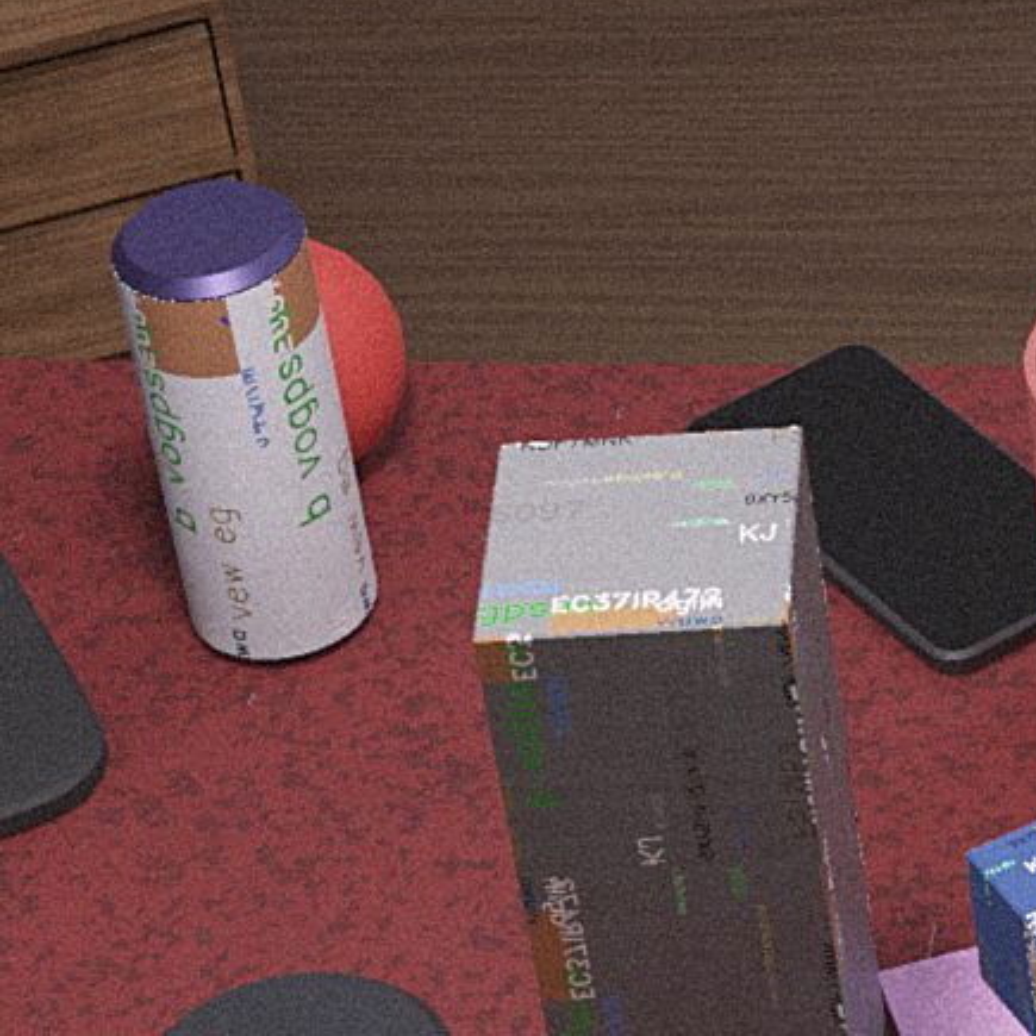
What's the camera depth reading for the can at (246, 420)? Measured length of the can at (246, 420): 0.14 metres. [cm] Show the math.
Actual span ≈ 14.0 cm (from the question)
Endpoints: (195, 183), (292, 659)
Span in the image = √((292 − 195)² + (659 − 183)²) = 486 px
Focal length ≈ 5810 px
Distance = focal length × actual span ÷ span in the image = 5810 × 14.0 ÷ 486 = 167.4 cm
